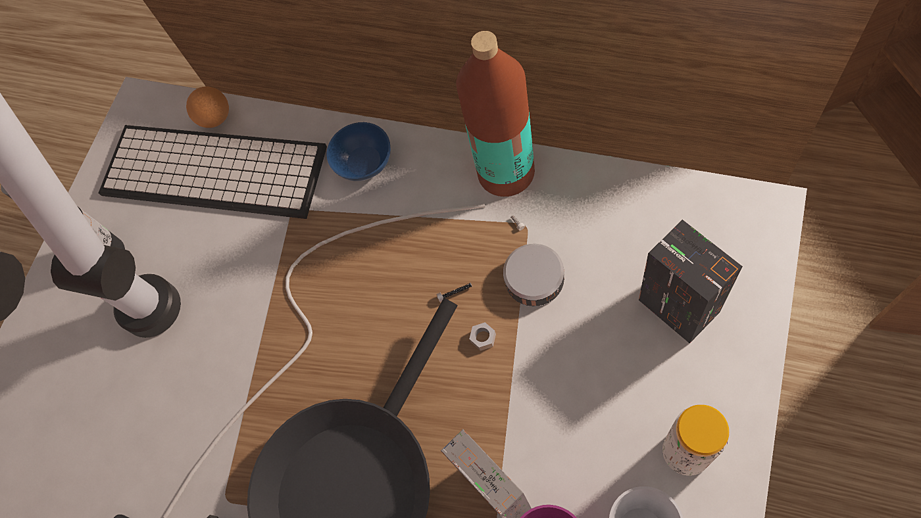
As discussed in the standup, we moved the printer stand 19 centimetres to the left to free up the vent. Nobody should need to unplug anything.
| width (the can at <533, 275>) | 8 centimetres. |
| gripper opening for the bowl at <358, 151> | 10 centimetres. |
